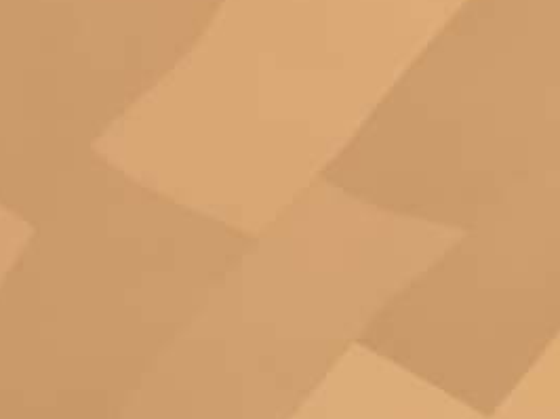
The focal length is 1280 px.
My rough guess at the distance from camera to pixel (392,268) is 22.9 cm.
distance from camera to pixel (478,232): 22.3 cm
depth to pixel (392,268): 22.4 cm
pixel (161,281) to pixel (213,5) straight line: 4.9 cm
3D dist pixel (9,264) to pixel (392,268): 6.6 cm
